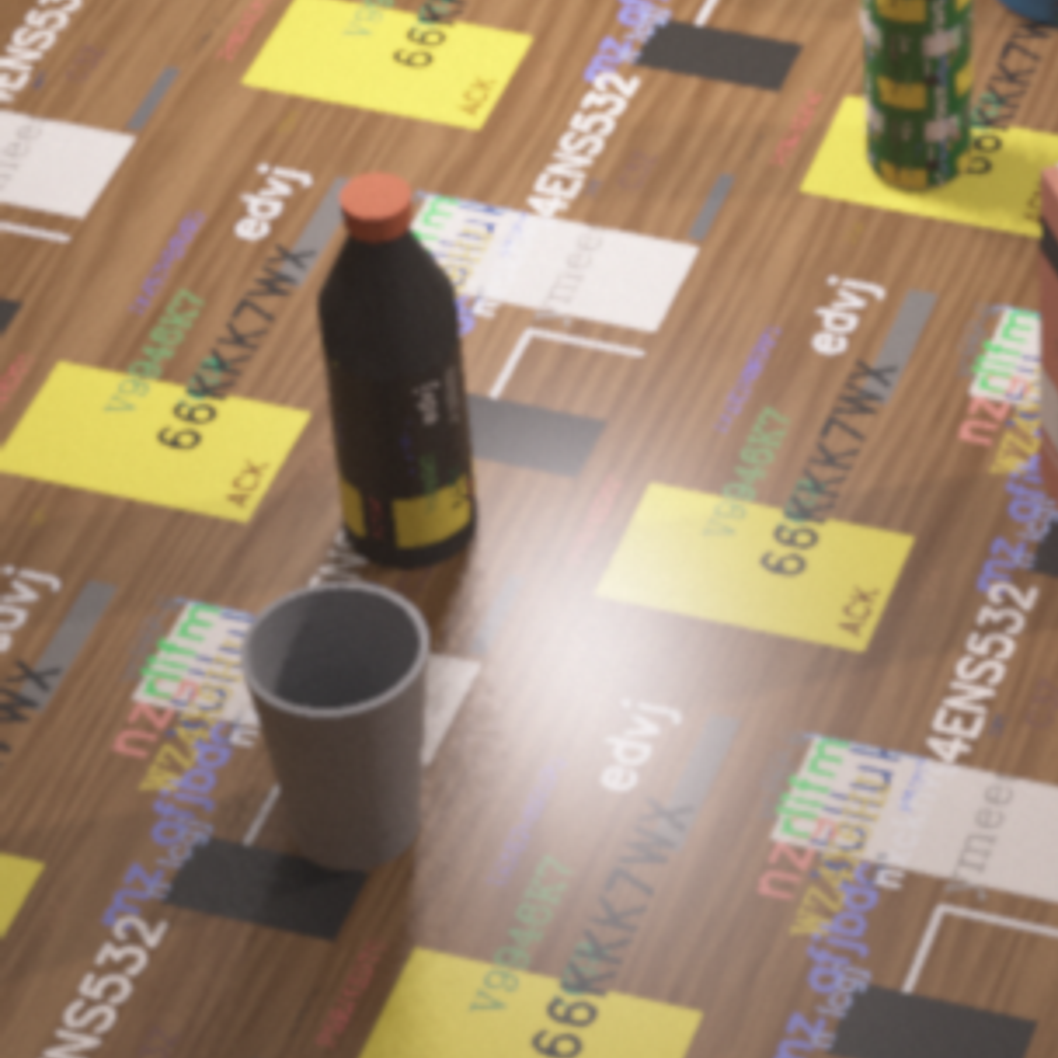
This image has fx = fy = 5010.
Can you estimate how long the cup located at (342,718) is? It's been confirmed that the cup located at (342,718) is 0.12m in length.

0.12m

